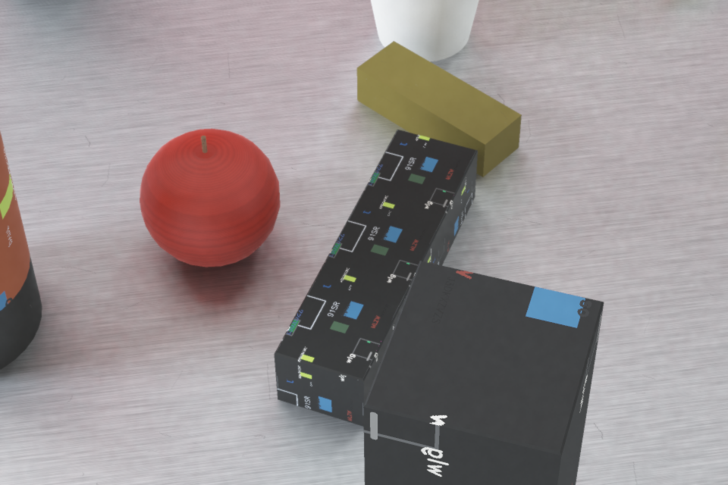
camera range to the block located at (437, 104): 36.3 inches.
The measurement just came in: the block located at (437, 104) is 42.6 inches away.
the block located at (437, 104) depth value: 42.6 inches.
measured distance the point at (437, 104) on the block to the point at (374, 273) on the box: 6.7 inches.
